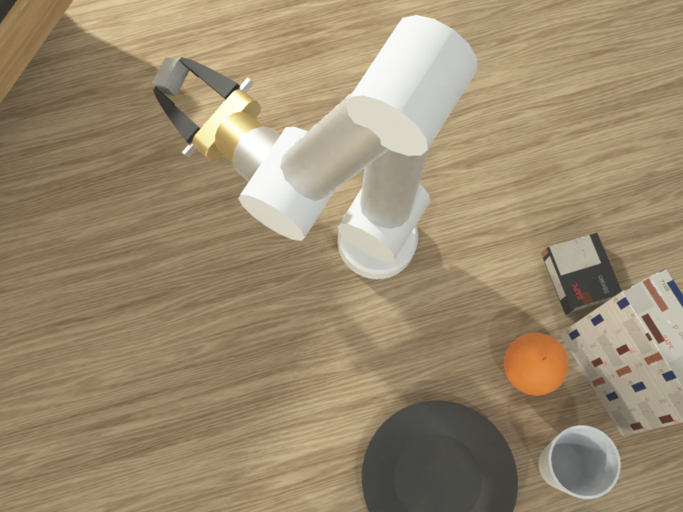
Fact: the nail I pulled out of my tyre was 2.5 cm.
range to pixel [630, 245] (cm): 116.3
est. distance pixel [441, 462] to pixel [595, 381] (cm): 22.1
